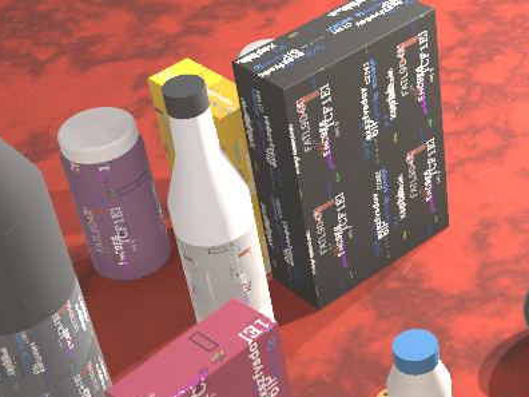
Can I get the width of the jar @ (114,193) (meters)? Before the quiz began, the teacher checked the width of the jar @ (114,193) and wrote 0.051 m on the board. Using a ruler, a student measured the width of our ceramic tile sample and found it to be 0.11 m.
0.051 m
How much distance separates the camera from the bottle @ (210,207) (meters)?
approximately 0.68 m
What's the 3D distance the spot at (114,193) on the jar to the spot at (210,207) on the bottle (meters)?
approximately 0.114 m
